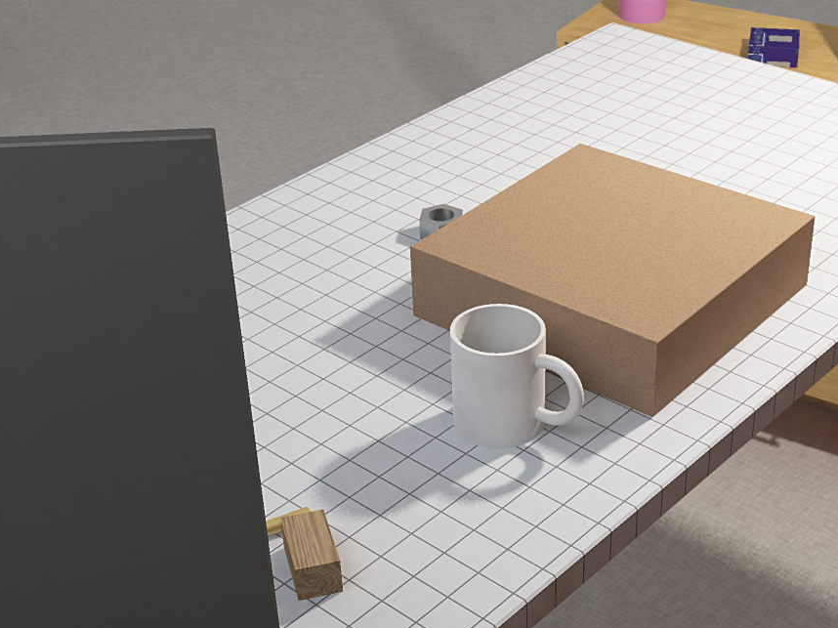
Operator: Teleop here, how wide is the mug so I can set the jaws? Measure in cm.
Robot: Roughly 9 cm
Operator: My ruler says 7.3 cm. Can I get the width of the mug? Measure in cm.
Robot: 7.3 cm
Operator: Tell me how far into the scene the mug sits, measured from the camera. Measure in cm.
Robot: Roughly 84.3 cm
